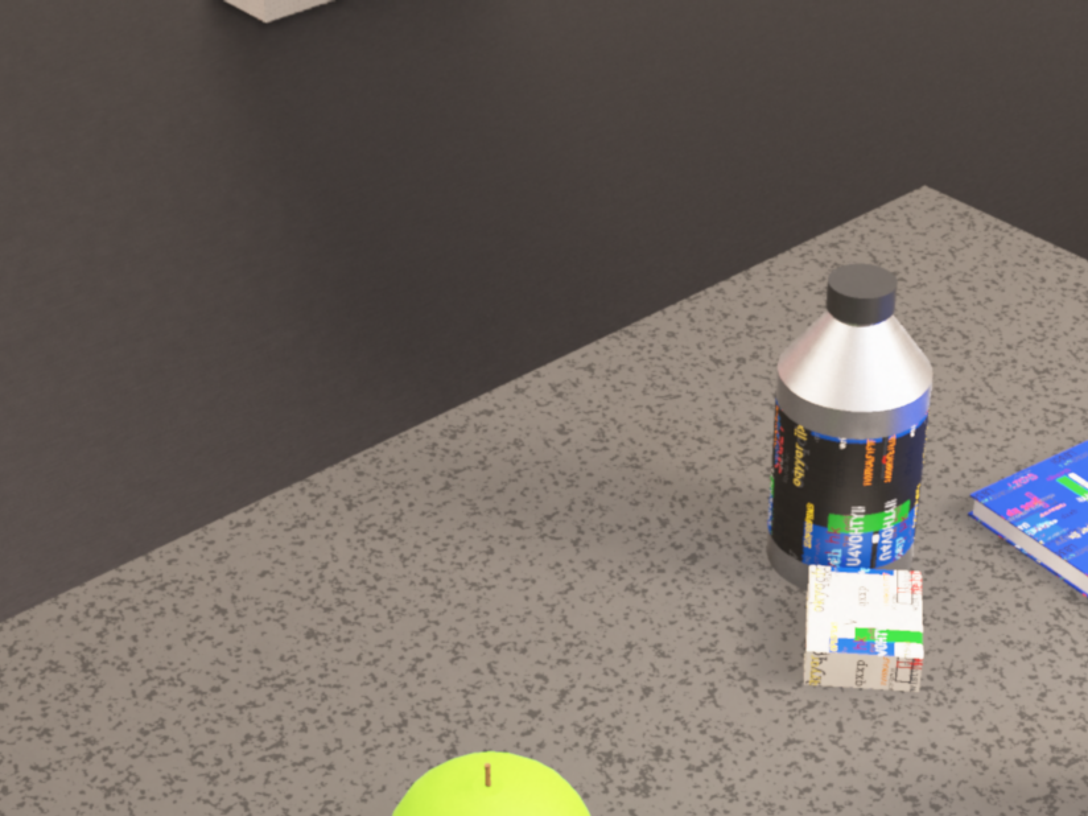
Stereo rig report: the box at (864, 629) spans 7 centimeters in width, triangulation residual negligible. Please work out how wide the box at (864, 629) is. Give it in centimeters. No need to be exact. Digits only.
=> 7
